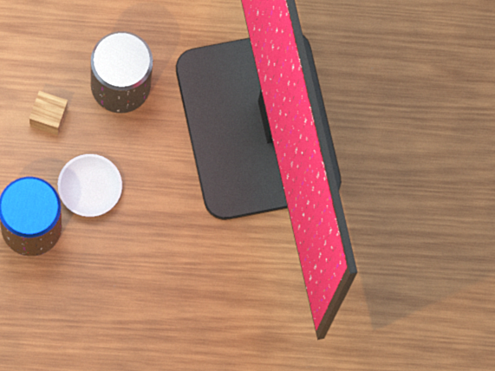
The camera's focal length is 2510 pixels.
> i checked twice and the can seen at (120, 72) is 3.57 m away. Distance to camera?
3.57 m
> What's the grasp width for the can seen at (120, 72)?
0.09 m
